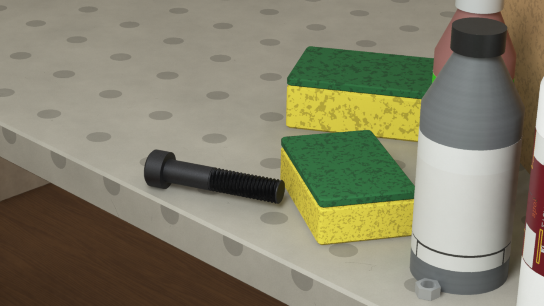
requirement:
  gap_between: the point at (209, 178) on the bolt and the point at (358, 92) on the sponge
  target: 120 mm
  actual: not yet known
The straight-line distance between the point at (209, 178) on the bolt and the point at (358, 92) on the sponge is 150 mm.
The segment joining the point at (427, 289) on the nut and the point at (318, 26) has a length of 479 mm.
